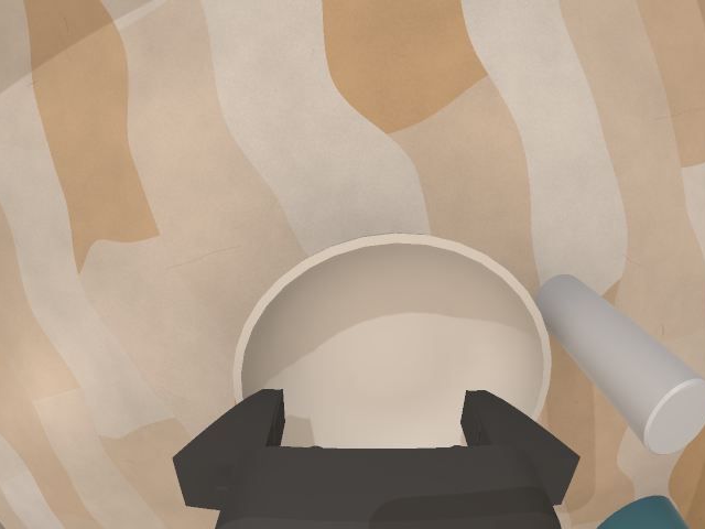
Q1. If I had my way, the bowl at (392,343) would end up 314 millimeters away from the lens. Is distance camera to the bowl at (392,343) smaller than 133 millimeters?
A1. No.

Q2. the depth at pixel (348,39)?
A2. ~148 millimeters.

